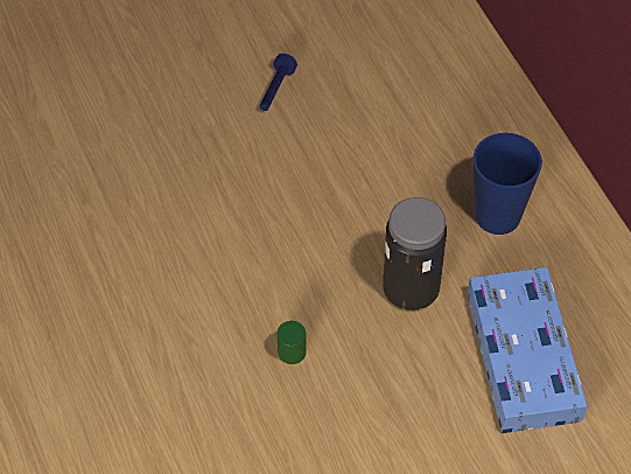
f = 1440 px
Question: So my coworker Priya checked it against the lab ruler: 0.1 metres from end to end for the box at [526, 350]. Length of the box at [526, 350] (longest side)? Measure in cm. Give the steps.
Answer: Real span = 10.0 cm (from the question)
So the length is 10.0 cm.
